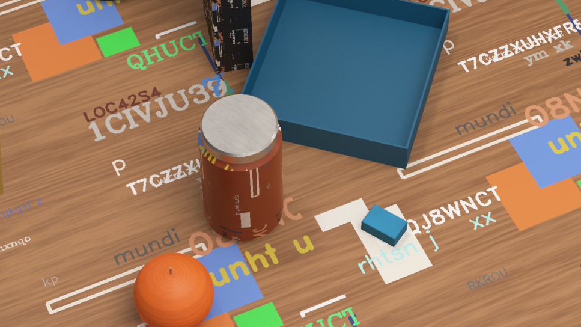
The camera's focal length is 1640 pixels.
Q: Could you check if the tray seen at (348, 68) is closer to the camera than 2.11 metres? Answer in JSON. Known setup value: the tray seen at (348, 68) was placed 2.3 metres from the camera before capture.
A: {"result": false}
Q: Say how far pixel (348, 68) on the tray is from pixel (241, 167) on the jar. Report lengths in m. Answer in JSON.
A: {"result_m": 0.36}
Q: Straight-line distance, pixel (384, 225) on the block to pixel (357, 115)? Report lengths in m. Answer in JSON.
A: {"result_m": 0.19}
